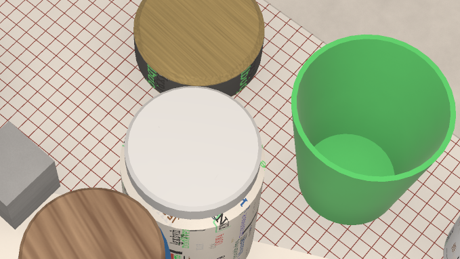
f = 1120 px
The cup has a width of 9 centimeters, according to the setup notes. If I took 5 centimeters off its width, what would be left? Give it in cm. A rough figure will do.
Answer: That would be 4 centimeters.
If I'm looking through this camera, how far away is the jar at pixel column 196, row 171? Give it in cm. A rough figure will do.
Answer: Depth: 46 centimeters.
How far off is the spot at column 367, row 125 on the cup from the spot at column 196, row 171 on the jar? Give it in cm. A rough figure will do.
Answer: 14 centimeters
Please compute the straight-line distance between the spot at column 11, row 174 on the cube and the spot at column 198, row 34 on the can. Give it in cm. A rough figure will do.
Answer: I get 12 centimeters.
